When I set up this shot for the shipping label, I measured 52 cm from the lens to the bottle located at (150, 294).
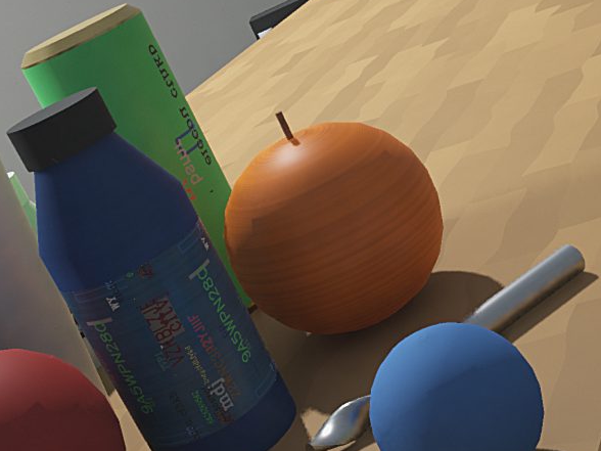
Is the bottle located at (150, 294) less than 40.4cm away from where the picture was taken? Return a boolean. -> False
